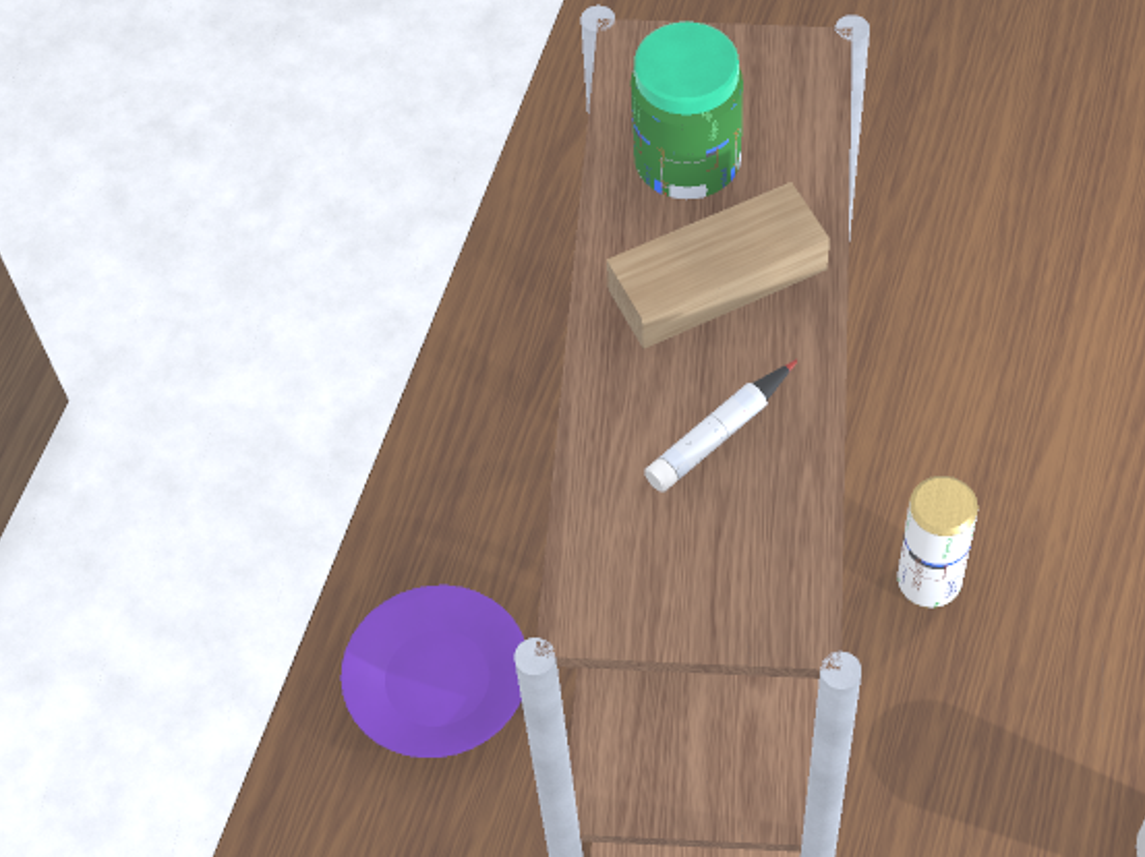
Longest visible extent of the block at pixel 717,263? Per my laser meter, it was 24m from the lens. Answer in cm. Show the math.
24m can't be right, so I'll go by the picture.
Depth ≈ 128.2 cm
Edges: (620, 306), (816, 222)
Size in pixels = √((816 - 620)² + (306 - 222)²) = 213 px
Focal length ≈ 2210 px
True size = depth · size in pixels / focal length = 128.2 · 213 / 2210 = 12.4 cm
